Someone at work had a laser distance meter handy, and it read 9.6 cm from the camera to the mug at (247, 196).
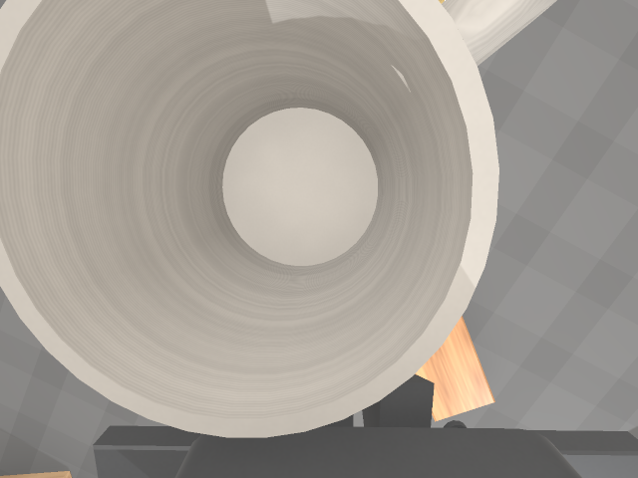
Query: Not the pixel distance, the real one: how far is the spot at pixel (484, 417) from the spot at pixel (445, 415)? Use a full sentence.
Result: Between the spot at pixel (484, 417) and the spot at pixel (445, 415), the distance is 2.3 cm.
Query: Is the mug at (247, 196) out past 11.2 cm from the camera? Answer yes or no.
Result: No
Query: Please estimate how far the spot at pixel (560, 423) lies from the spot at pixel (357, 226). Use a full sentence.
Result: Measured in 3D, the distance from the spot at pixel (560, 423) to the spot at pixel (357, 226) is 10.4 cm.
